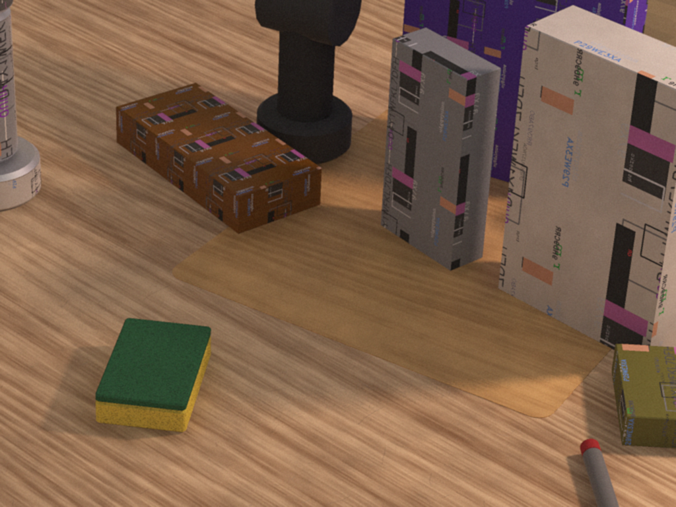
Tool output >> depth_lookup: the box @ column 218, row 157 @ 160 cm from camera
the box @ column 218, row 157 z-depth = 160 cm
